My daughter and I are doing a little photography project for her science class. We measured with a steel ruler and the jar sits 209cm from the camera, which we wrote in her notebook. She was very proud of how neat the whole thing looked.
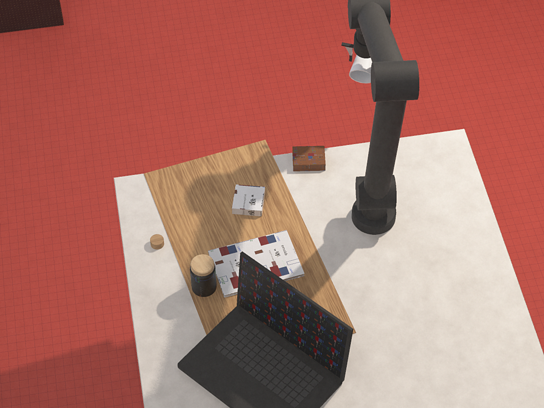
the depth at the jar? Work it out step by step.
Distance from the camera = 209.0 cm (from the question)
No estimate is needed, so the answer is 209.0 cm.
